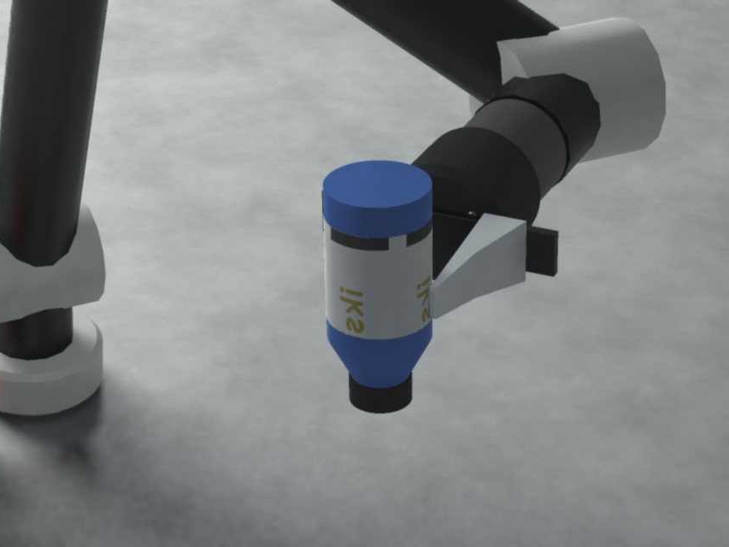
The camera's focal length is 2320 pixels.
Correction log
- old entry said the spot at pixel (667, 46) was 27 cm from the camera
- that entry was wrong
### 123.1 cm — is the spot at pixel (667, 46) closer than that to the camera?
no

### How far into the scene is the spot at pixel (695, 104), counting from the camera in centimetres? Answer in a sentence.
The distance between the lens and the spot at pixel (695, 104) is 201.8 cm.

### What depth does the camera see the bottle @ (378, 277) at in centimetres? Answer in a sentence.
The camera sees the bottle @ (378, 277) at a depth of 103.9 cm.

